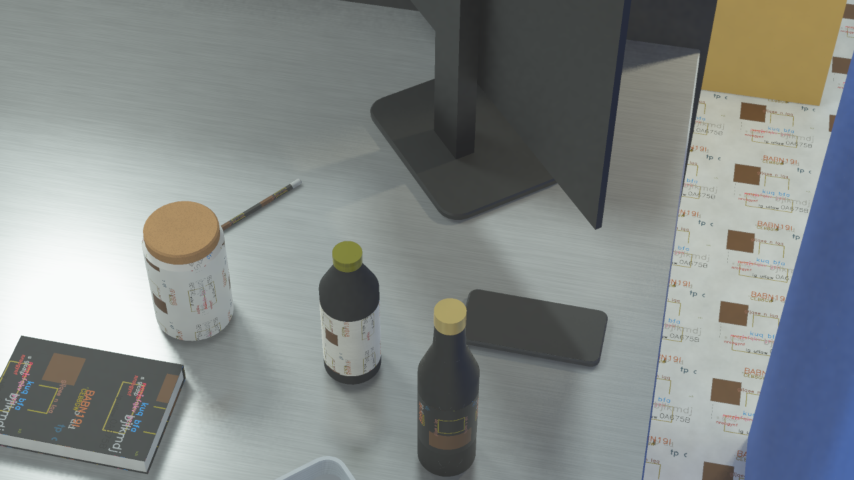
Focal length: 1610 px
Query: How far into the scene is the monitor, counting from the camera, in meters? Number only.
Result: 1.7
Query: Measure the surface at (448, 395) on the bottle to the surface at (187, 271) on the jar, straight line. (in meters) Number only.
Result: 0.31
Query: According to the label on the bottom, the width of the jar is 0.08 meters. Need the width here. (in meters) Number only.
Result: 0.08
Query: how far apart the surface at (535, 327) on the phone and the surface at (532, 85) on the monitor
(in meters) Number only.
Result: 0.25
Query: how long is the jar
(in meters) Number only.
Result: 0.15
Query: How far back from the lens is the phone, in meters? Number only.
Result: 1.68
